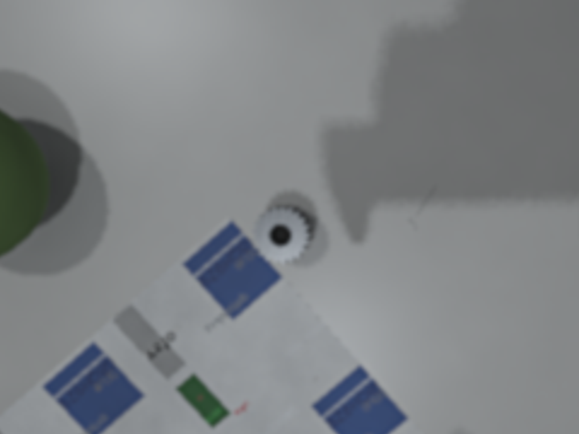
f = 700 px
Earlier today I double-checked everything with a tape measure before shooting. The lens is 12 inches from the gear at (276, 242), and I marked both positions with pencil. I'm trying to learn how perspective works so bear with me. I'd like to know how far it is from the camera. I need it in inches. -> 12 inches, going by the figure you gave.
